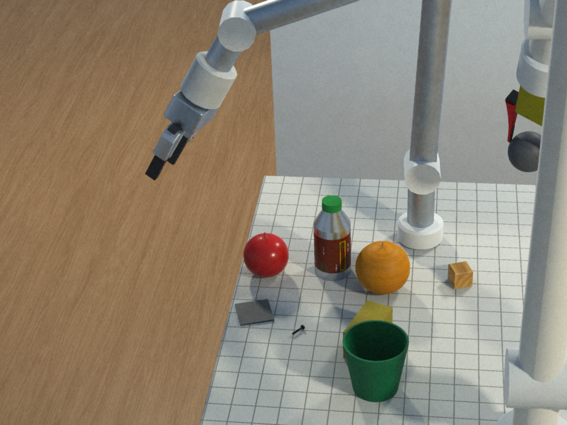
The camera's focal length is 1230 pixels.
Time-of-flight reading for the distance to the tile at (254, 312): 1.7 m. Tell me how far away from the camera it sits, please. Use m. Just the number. 1.7
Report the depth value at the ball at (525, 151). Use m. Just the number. 1.55
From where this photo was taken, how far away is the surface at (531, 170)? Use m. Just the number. 1.56
